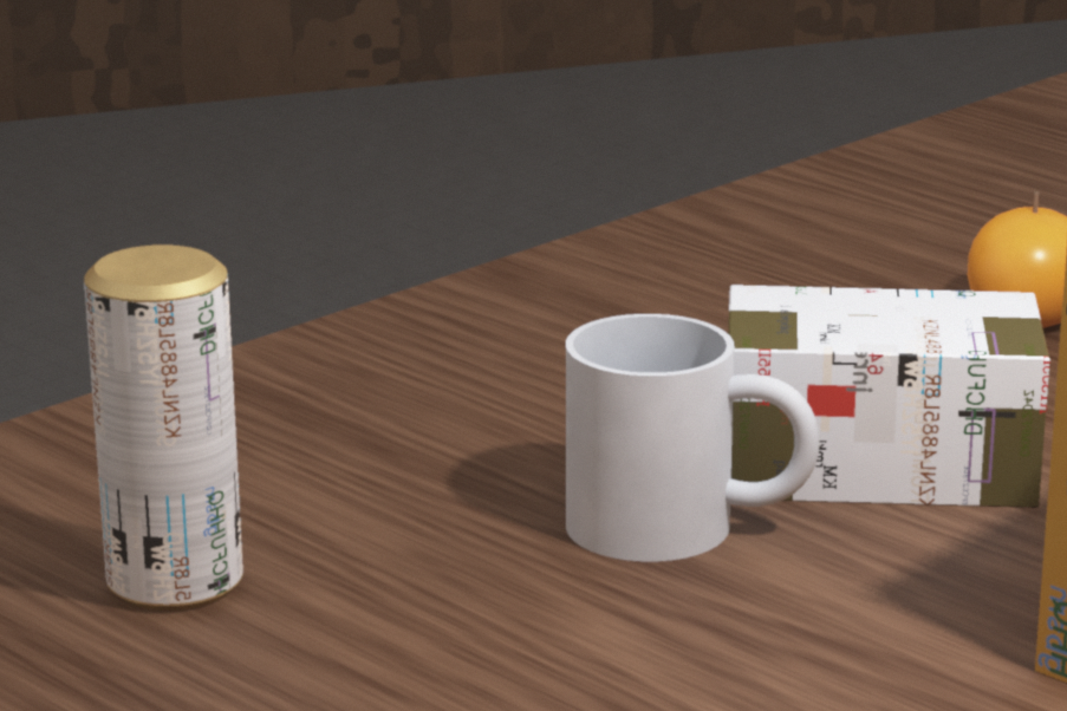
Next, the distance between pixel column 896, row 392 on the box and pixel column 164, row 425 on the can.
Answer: ~30.6 cm
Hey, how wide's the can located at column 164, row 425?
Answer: ~5.2 cm
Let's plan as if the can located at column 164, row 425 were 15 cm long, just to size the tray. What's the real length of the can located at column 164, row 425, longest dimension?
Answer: ~14 cm
